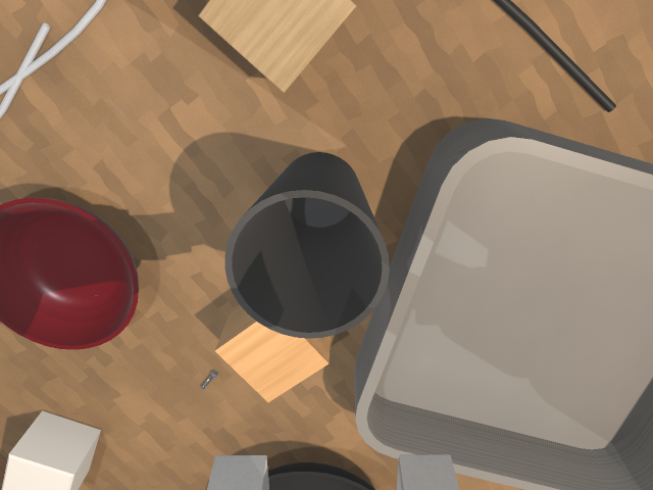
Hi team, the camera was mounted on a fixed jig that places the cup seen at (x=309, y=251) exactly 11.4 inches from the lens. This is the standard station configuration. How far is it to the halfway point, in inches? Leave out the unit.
5.7
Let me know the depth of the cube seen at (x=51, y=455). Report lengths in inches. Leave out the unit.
14.1
